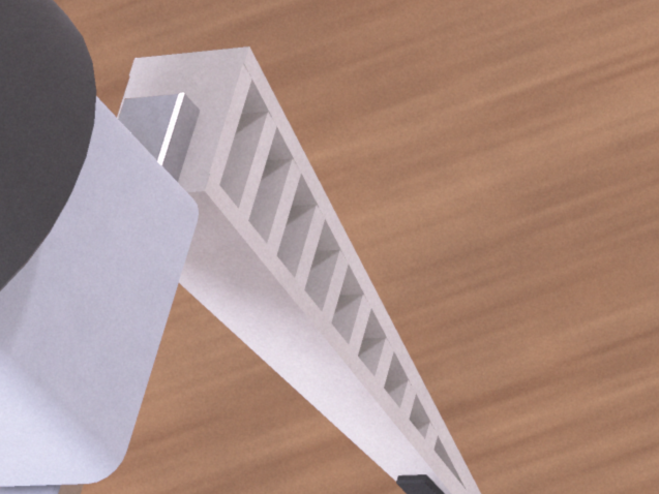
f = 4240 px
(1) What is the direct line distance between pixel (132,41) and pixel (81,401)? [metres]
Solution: 0.426 m
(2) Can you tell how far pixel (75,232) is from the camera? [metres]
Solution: 0.622 m
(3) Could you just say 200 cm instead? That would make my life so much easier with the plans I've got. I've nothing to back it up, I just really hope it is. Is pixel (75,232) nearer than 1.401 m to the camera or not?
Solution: yes
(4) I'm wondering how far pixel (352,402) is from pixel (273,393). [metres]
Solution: 0.316 m
